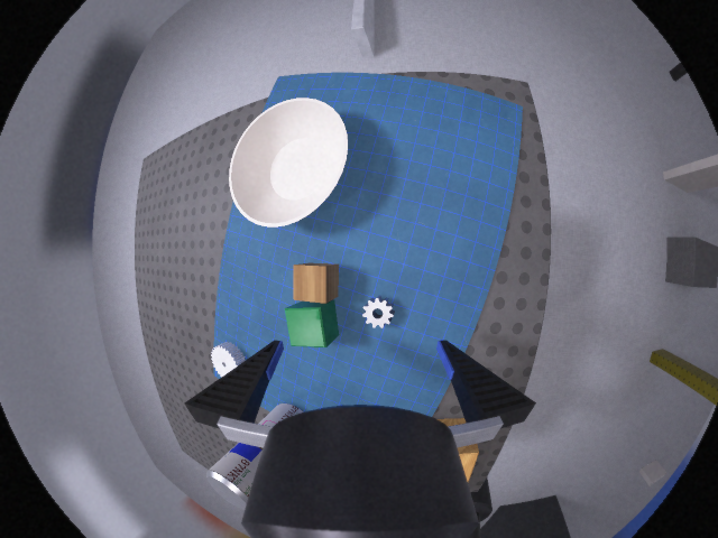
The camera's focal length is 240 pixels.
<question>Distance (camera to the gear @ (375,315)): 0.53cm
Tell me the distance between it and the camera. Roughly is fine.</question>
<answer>It looks closer to 20cm, so I'd double-check that 0.53cm.</answer>
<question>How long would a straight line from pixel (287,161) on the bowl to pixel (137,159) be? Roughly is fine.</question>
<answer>About 258cm, straight-line.</answer>
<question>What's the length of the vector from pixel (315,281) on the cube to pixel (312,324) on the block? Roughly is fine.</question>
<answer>Straight line: 3cm.</answer>
